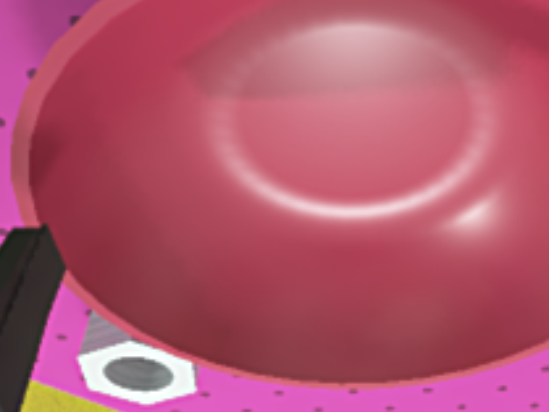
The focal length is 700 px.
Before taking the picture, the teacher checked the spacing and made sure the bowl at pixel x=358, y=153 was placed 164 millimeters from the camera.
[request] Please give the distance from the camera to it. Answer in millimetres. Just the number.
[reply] 164
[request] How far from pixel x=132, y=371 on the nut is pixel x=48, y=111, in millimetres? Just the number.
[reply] 130
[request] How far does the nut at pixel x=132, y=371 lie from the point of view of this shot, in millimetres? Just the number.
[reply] 233
